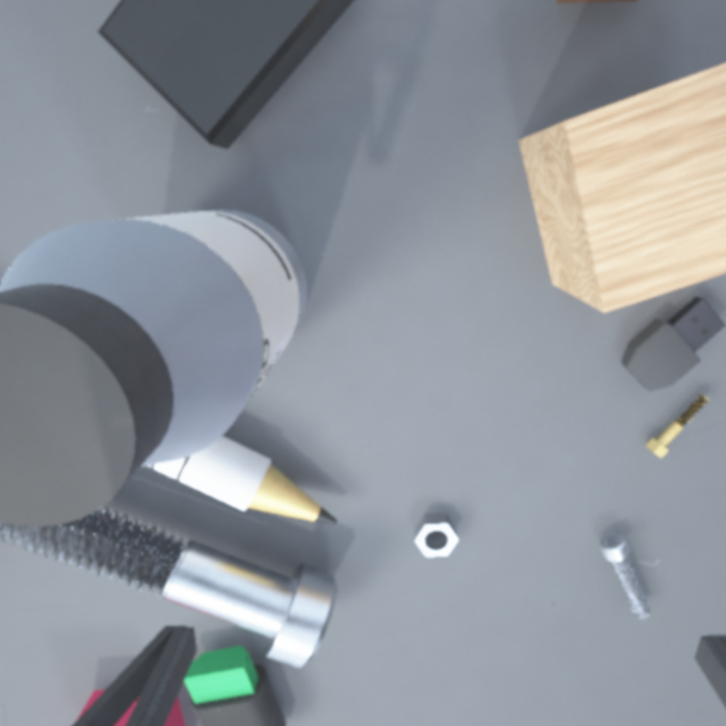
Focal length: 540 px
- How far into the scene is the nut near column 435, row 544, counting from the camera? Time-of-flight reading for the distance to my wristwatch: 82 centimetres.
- 18.5 centimetres
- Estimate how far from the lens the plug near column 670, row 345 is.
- 15.5 centimetres
